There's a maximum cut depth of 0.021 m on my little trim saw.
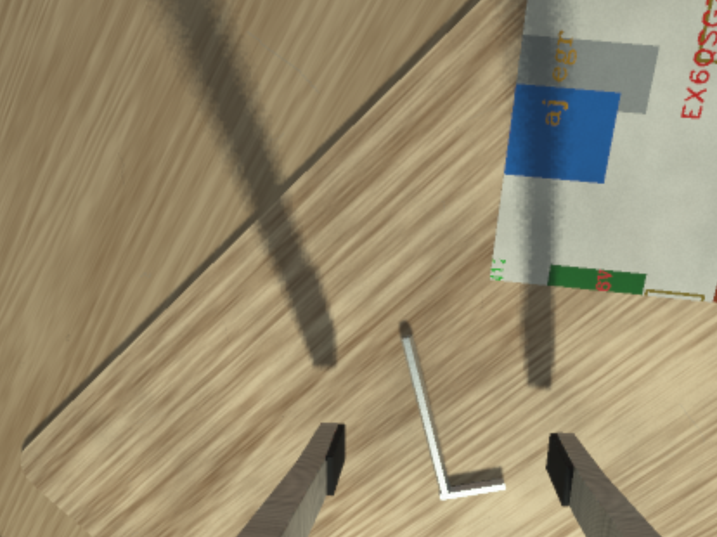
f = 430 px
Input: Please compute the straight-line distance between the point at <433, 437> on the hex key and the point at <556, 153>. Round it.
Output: 0.12 m
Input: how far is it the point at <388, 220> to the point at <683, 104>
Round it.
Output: 0.11 m
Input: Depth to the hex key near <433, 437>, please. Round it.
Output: 0.17 m
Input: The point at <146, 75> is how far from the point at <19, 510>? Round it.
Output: 0.21 m
